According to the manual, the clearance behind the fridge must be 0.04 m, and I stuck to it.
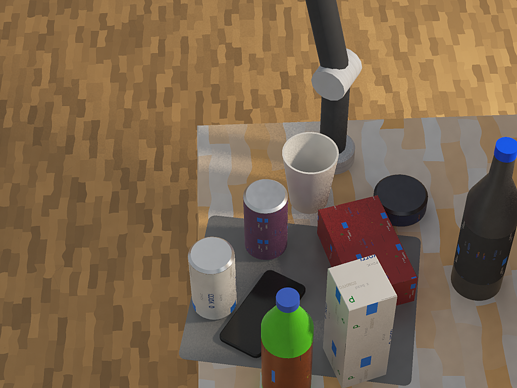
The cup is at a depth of 1.8 m.
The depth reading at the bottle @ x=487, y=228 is 1.56 m.
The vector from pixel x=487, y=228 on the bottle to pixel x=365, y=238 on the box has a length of 0.21 m.
